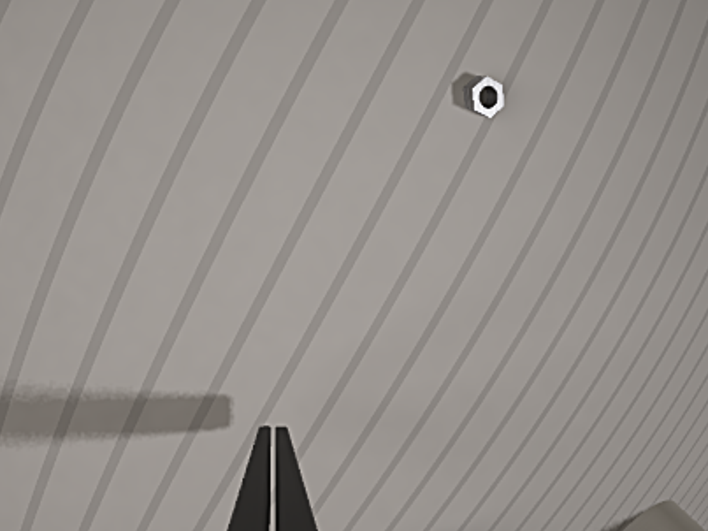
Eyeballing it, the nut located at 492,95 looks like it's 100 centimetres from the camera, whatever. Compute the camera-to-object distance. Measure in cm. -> Approximately 15 cm.
